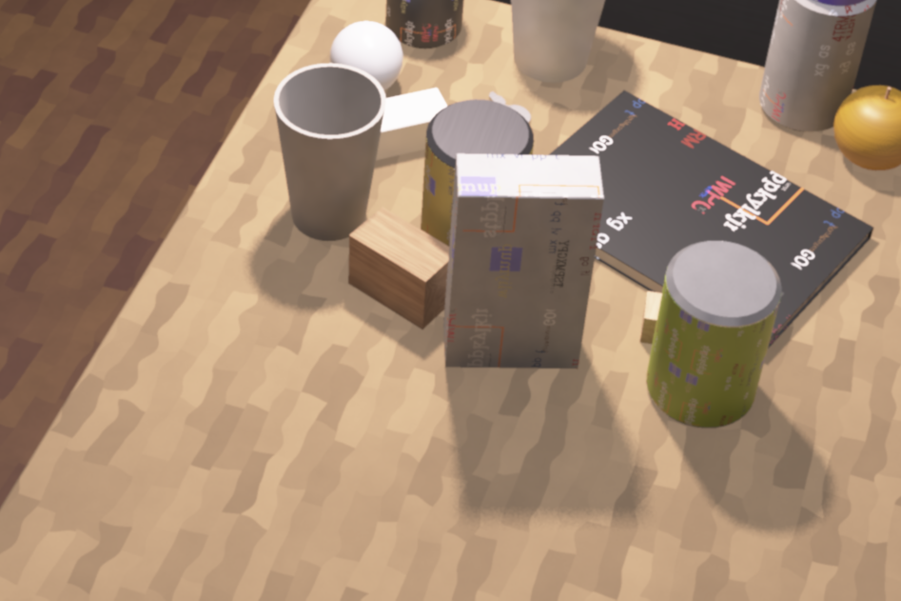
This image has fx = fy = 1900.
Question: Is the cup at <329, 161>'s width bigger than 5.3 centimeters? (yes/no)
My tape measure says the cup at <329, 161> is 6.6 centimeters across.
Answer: Yes.

